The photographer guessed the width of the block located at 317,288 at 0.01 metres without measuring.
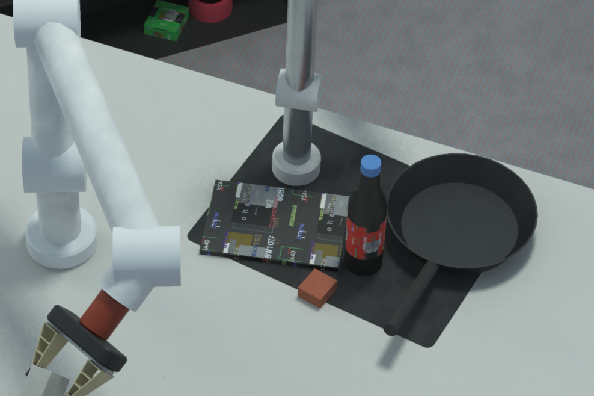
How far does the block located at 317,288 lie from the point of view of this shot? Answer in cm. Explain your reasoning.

Actual span ≈ 4.9 cm
Edges: (303, 280), (331, 295)
Span in pixels = √((331 − 303)² + (295 − 280)²) = 32 px
Focal length ≈ 2090 px
Depth = focal length × actual span / span in pixels = 2090 × 4.9 / 32 = 320.0 cm
